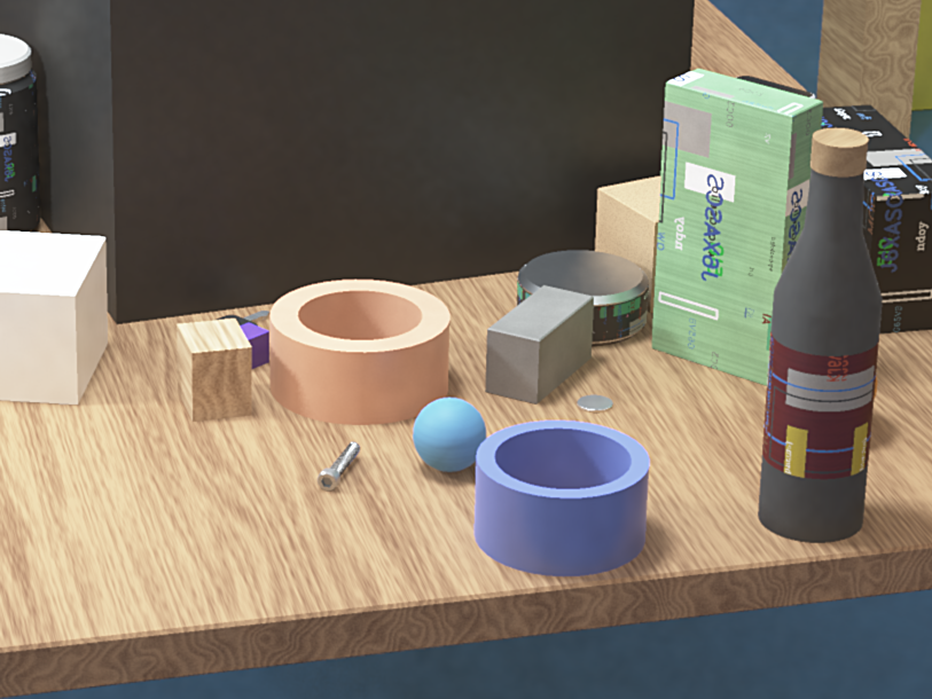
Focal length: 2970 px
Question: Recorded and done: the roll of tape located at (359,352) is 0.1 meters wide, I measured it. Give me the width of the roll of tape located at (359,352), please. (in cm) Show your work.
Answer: Real size = 10.0 cm, as given
Answer: 10.0 cm
